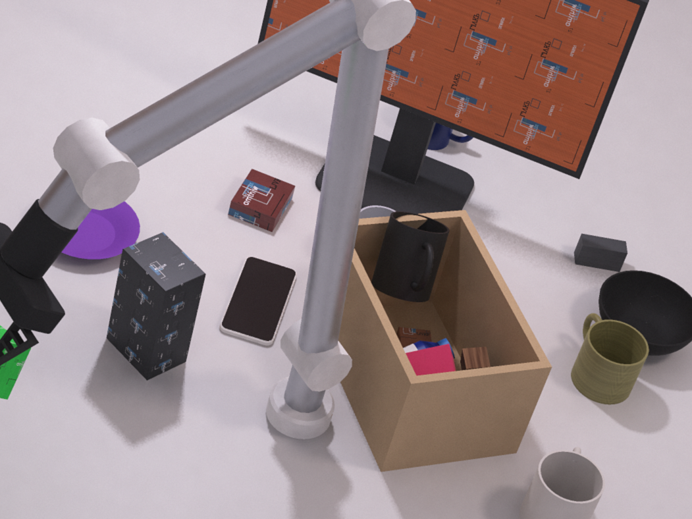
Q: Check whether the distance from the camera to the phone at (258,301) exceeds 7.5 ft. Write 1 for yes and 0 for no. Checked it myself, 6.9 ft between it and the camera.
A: 0
